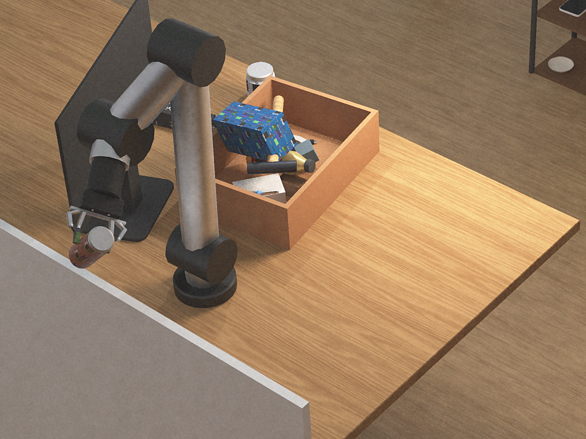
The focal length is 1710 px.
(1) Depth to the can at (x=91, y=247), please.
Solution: approximately 3.26 m
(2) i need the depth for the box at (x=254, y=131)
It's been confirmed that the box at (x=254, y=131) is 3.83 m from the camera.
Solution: 3.83 m
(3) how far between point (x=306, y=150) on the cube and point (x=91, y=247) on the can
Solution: approximately 0.84 m
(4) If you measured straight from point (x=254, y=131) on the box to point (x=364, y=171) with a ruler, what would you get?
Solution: approximately 0.32 m
